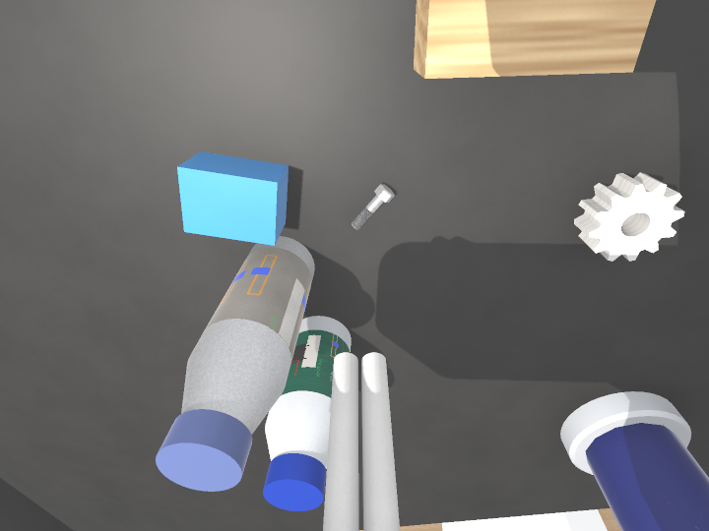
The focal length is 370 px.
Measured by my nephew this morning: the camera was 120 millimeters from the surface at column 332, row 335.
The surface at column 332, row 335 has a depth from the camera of 120 millimeters.
